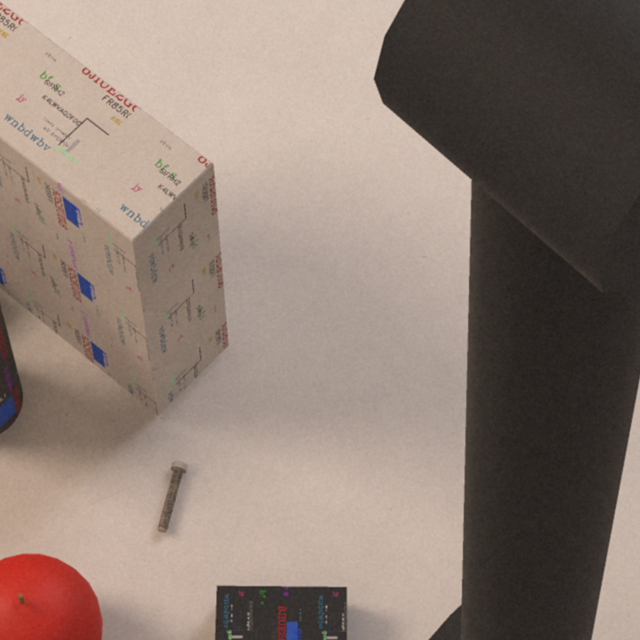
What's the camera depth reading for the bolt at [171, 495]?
That's 1.381 meters.
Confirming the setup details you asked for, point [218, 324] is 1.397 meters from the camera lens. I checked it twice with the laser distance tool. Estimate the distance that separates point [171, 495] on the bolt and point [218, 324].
0.102 meters
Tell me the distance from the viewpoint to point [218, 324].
1.397 meters.
